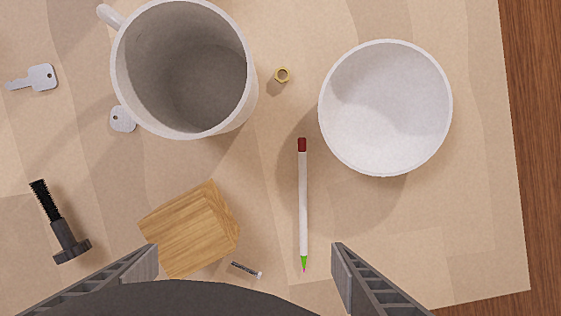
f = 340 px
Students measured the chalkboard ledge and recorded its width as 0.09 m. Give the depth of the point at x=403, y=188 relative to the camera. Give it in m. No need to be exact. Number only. 0.31
